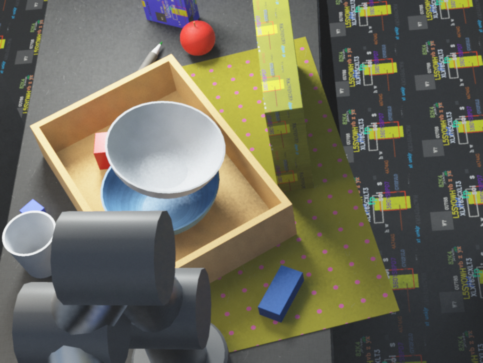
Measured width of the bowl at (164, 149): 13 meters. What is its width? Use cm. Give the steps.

13 meters can't be right, so I'll go by the picture.
Distance ~ 160.9 cm
Opposite edges: (105, 150), (224, 150)
Size in pixels = 224 - 105 = 119 px
Focal length ~ 1080 px
True size = distance * size in pixels / focal length = 160.9 * 119 / 1080 = 17.7 cm
